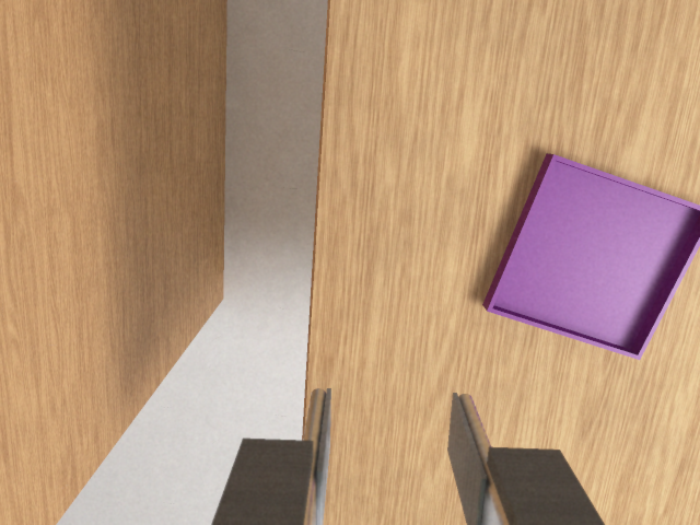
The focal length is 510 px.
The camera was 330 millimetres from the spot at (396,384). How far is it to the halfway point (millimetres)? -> 165 millimetres.
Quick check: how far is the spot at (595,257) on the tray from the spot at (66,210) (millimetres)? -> 423 millimetres.
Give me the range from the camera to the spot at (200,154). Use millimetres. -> 839 millimetres.
